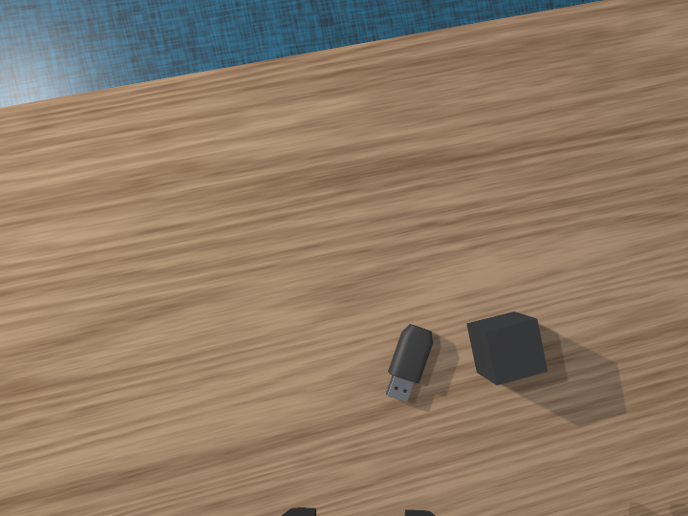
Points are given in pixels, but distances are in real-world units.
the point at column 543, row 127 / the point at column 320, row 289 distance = 16 centimetres
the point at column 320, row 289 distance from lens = 33 centimetres
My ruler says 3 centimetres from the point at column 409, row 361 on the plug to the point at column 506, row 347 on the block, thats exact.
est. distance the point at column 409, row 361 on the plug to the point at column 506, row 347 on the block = 3 centimetres
